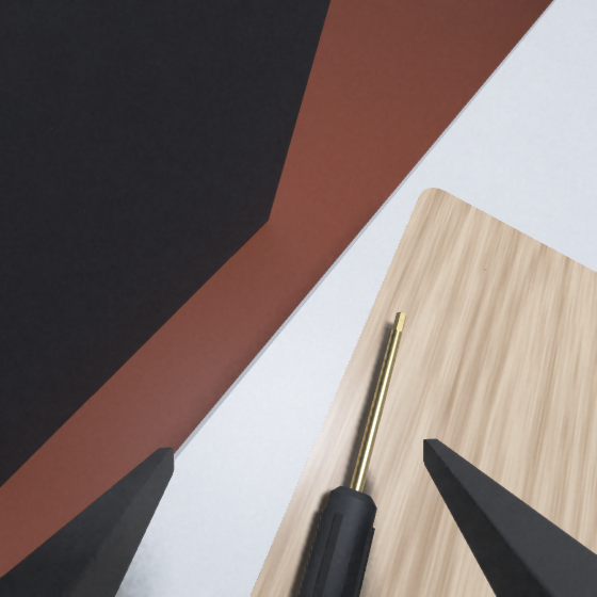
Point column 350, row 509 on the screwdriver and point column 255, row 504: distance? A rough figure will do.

4 cm

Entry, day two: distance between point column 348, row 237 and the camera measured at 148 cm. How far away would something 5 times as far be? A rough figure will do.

740 cm

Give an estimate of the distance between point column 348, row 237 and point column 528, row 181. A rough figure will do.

119 cm

